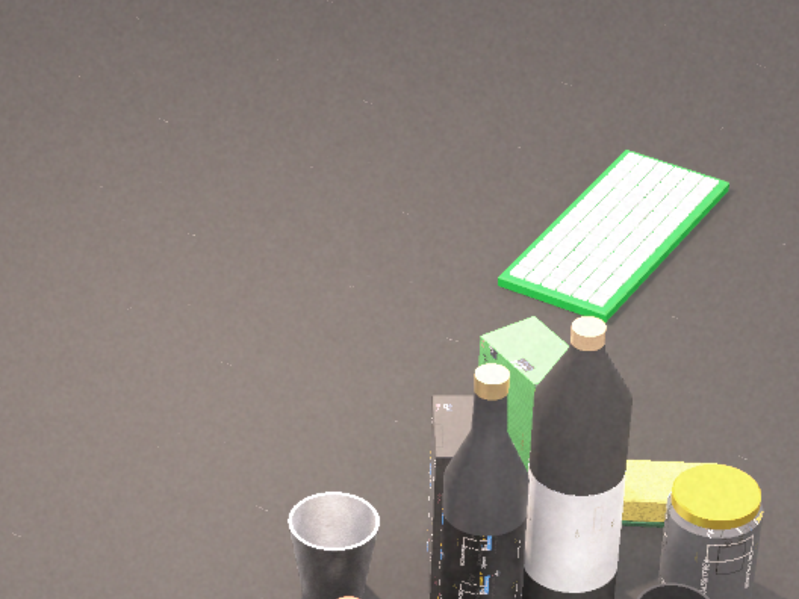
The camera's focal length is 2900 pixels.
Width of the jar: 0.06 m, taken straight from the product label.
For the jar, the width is 0.06 m.
